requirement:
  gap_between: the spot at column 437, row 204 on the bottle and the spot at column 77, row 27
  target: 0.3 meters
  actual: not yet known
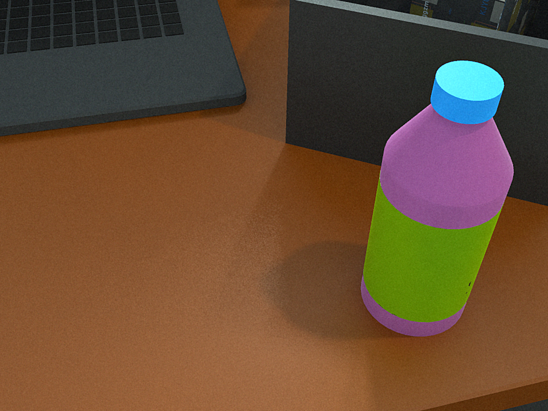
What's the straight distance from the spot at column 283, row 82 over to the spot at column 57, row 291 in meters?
around 0.26 meters

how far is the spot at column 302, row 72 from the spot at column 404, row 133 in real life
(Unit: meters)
around 0.15 meters

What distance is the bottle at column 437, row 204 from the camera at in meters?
around 0.31 meters

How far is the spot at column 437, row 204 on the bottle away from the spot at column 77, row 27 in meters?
around 0.41 meters

